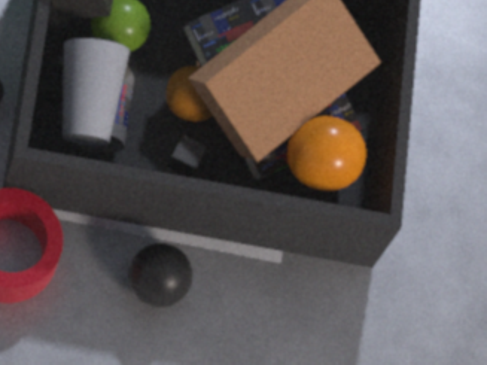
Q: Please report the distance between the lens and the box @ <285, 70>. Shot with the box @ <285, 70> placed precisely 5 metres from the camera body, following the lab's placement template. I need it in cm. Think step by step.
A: Depth = 500.0 cm (as stated)
So the depth is 500.0 cm.
